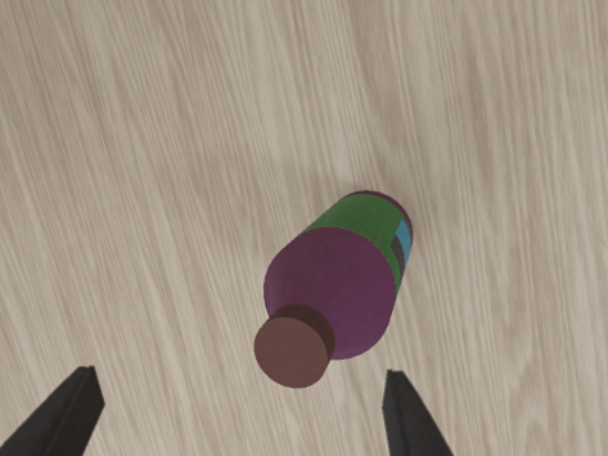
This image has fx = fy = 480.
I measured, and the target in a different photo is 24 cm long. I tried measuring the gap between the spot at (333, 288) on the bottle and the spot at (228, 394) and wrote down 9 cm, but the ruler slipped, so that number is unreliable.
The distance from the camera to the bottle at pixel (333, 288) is 20 cm.
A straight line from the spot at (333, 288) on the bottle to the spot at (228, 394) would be 26 cm long.
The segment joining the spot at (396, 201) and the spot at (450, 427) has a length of 18 cm.
